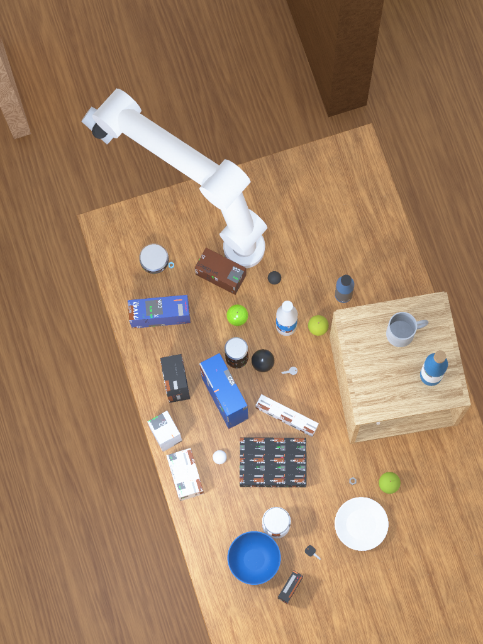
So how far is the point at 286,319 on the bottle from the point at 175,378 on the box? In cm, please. roughly 35cm
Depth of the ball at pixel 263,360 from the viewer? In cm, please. roughly 455cm
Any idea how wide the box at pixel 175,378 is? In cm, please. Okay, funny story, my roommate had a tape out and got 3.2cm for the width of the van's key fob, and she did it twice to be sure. roughly 6cm
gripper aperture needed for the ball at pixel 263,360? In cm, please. roughly 6cm
